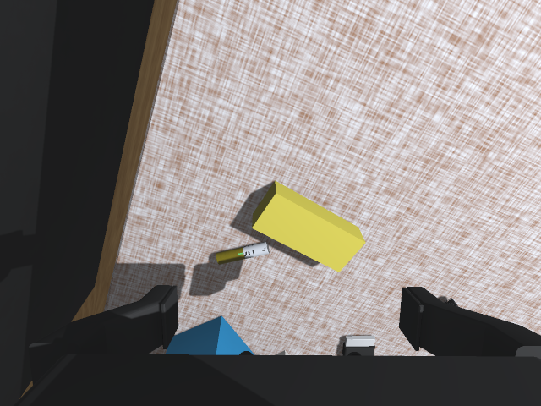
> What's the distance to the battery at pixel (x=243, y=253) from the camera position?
roughly 27 cm
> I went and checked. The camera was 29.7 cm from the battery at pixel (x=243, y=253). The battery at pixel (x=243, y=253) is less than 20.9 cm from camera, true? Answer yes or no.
no
